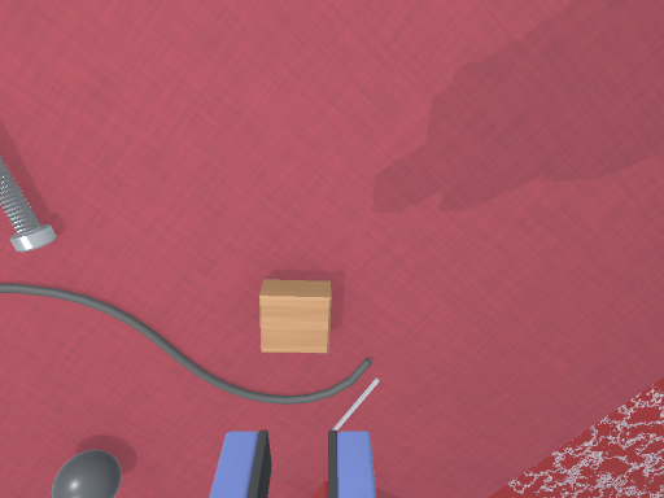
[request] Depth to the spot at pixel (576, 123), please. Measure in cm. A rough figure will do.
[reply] 20
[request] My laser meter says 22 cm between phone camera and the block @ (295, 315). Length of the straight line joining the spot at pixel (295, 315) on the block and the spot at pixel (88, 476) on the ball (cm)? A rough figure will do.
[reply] 18
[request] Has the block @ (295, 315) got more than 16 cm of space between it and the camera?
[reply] Yes
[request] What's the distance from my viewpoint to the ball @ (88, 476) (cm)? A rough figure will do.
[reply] 26
